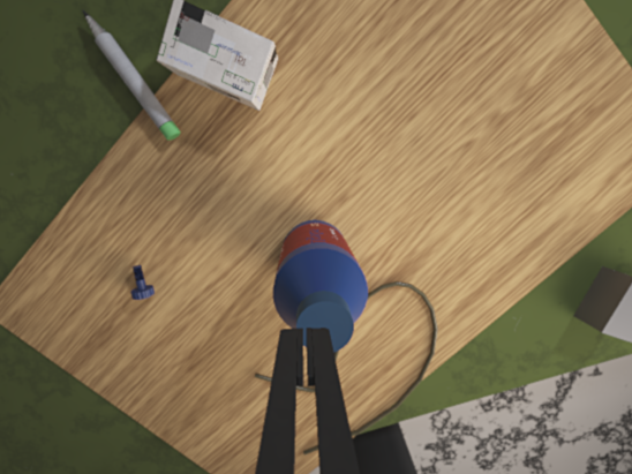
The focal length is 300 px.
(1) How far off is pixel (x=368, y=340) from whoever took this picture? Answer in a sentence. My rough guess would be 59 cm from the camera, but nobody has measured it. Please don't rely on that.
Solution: The depth of pixel (x=368, y=340) is 31.5 cm.
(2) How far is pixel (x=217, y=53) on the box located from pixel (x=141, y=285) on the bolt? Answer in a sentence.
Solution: Measured point to point, pixel (x=217, y=53) on the box and pixel (x=141, y=285) on the bolt are 20.7 cm apart.
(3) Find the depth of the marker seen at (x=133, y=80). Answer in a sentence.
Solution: Along the camera's viewing axis, the marker seen at (x=133, y=80) is 23.4 cm out.
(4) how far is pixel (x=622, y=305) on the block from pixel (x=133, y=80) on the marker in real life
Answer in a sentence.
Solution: Going straight from pixel (x=133, y=80) on the marker to pixel (x=622, y=305) on the block covers 46.3 cm.
